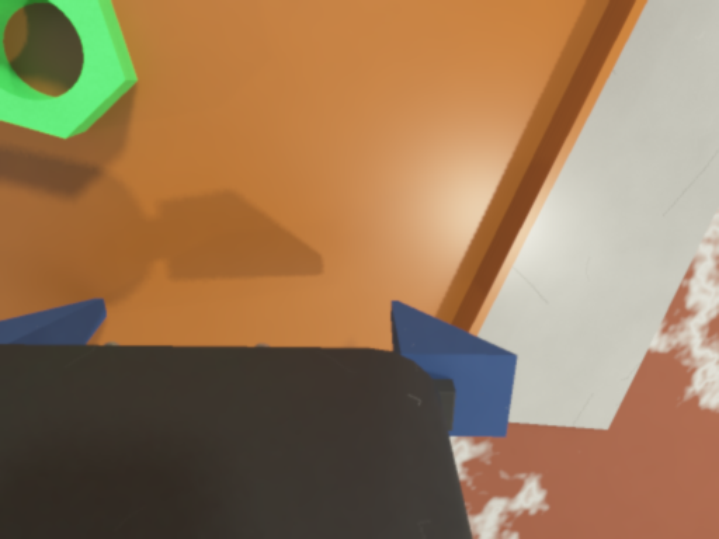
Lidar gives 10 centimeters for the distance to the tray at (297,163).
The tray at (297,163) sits 10 centimeters from the camera.
